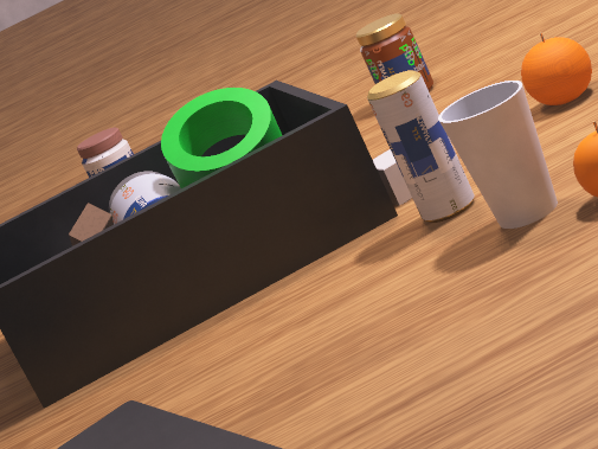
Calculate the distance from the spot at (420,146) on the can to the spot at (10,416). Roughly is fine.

0.5 metres

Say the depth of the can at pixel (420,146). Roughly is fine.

1.4 metres

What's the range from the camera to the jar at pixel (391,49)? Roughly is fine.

1.9 metres

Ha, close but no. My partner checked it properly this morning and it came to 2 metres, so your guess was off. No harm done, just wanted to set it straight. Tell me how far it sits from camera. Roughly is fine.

2 metres

